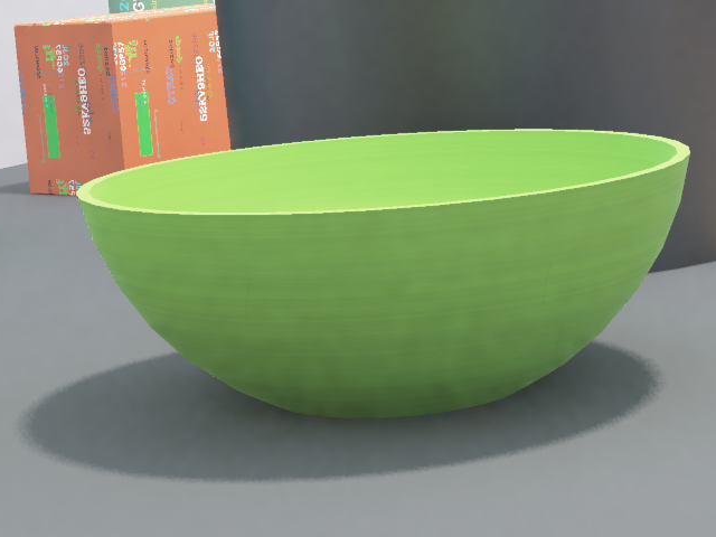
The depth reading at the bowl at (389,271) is 421 millimeters.
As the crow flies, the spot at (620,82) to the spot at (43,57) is 383 millimeters.
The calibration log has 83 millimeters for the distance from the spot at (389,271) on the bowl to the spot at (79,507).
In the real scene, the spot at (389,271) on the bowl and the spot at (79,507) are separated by 83 millimeters, point to point.
